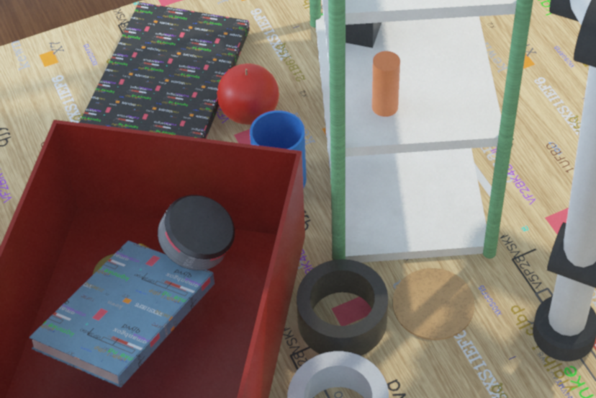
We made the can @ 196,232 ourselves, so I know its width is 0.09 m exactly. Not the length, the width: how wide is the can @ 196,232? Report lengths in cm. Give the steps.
Actual size = 9.0 cm (from the question)
Answer: 9.0 cm
